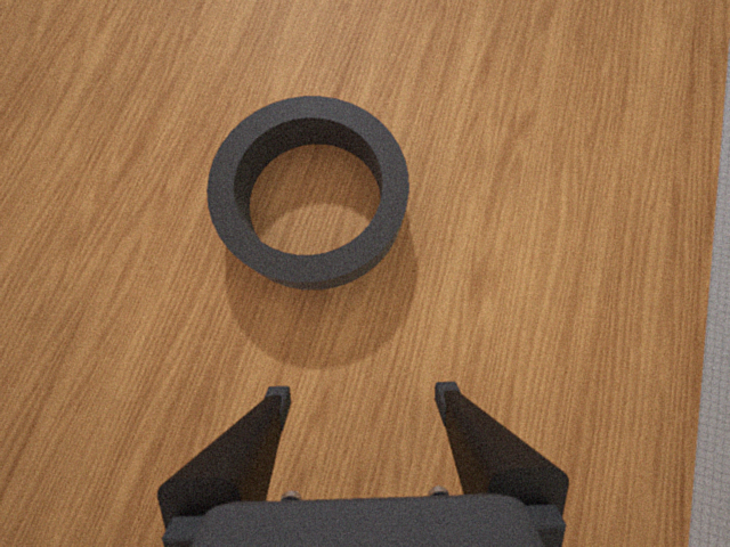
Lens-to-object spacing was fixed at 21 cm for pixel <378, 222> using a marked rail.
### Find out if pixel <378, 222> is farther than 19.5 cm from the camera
yes

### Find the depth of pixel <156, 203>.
24.7 cm.

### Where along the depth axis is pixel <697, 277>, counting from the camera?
The camera is 23.3 cm from pixel <697, 277>.

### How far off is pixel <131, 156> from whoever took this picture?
The depth is 25.5 cm.

